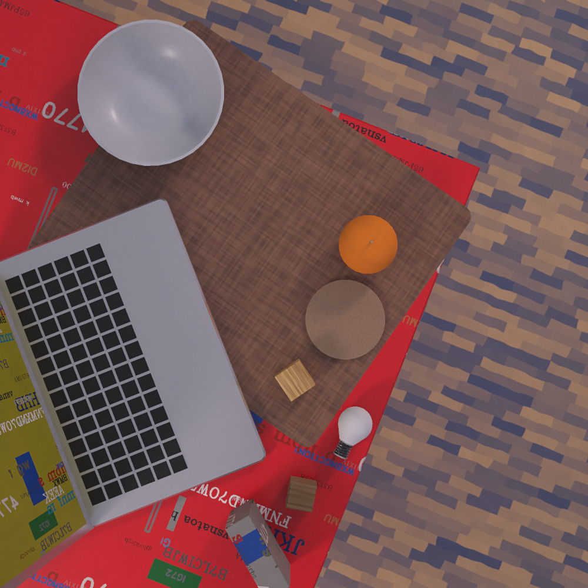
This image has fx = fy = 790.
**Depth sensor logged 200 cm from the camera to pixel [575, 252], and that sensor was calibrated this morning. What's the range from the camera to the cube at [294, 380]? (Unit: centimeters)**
96.7 cm

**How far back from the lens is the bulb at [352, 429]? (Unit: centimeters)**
96.1 cm

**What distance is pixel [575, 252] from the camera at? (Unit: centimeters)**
200 cm

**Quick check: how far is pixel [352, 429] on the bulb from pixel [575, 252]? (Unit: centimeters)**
125.2 cm

